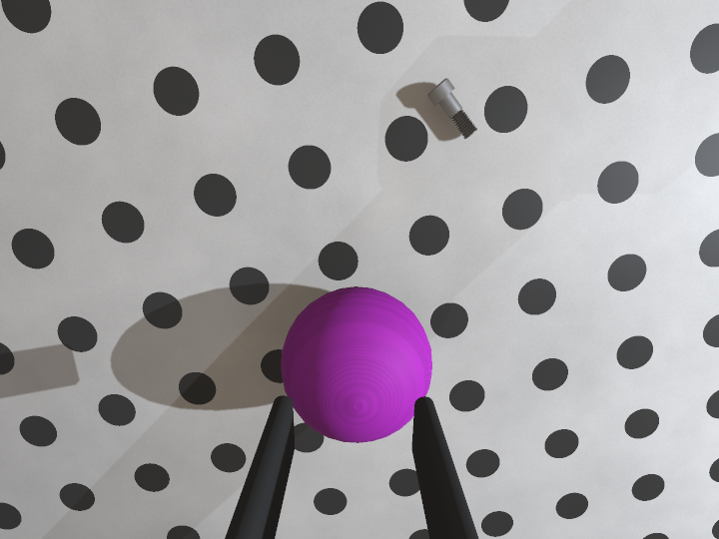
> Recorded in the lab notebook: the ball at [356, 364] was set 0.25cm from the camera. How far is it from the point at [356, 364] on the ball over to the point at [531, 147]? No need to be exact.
11cm
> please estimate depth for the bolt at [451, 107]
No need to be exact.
14cm
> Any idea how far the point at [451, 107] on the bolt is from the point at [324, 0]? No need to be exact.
6cm
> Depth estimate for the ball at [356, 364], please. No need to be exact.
0.25cm can't be right. It looks like about 11cm.
